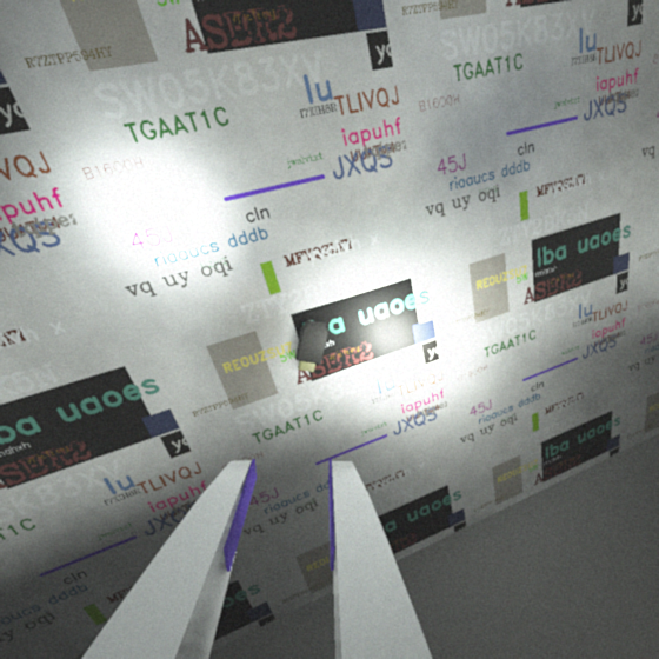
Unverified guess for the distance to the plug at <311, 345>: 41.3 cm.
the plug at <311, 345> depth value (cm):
19.3
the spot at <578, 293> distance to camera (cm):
25
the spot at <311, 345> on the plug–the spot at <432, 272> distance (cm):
11.2
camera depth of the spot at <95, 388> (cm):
17.5
